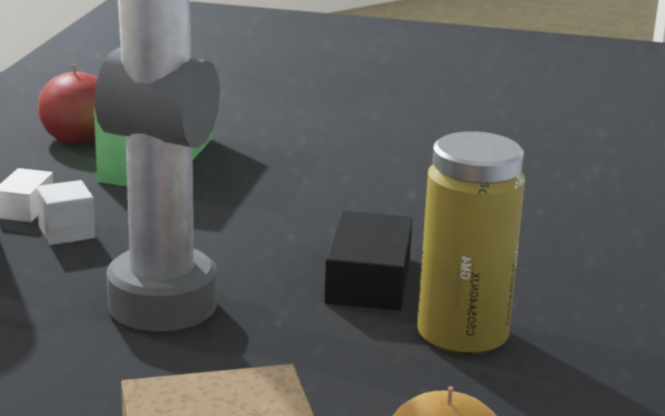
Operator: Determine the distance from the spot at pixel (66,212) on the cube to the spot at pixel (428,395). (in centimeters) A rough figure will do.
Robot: 40
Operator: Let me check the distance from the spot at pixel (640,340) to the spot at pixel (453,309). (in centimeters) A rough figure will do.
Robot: 14
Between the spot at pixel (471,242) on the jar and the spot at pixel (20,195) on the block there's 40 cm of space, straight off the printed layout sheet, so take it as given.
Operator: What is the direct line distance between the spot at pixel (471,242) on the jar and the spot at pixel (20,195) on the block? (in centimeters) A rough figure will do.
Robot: 40
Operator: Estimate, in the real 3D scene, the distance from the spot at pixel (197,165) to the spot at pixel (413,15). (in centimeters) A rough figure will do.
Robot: 328
